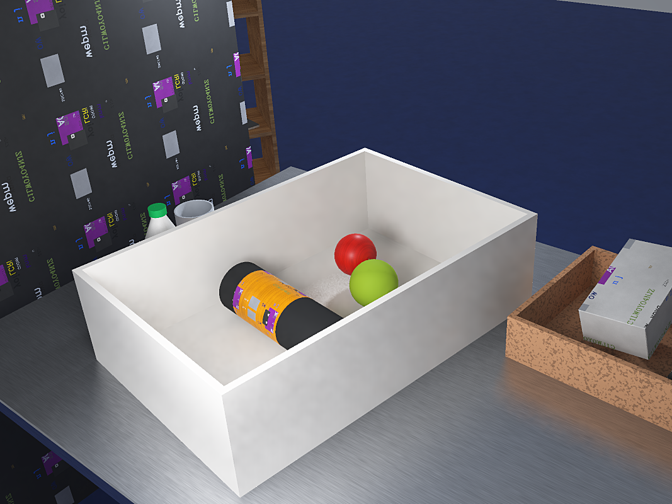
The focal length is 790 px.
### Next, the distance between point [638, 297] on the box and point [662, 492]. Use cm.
27.6

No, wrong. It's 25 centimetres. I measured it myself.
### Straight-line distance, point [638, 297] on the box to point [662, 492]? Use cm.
25

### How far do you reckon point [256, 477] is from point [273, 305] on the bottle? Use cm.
26.7

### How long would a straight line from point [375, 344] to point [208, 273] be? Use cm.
35.5

